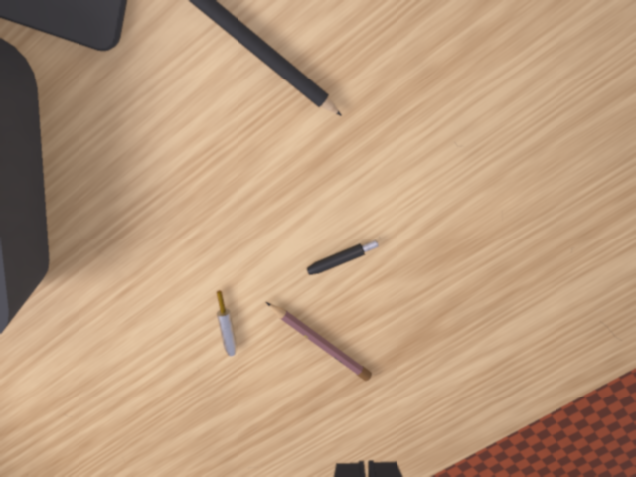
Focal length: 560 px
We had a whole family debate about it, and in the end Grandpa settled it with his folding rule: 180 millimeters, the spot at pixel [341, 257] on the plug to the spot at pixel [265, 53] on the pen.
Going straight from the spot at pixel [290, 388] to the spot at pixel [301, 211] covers 195 millimeters.
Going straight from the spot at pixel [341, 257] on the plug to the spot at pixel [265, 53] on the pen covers 180 millimeters.
